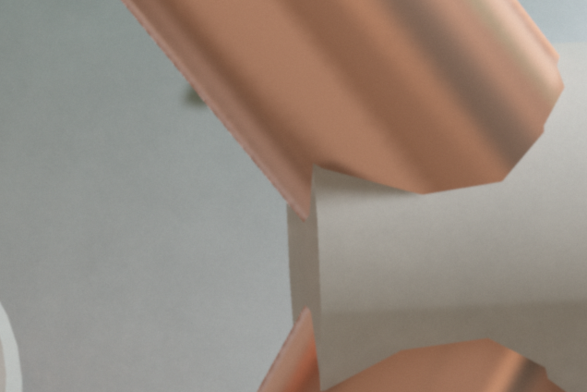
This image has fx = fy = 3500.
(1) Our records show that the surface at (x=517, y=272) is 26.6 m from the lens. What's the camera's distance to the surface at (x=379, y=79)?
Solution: 26.2 inches
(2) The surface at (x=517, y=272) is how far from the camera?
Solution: That 26.6 m doesn't fit this picture. I'd estimate 26.6 inches.
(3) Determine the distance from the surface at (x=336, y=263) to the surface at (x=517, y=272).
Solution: 1.4 inches
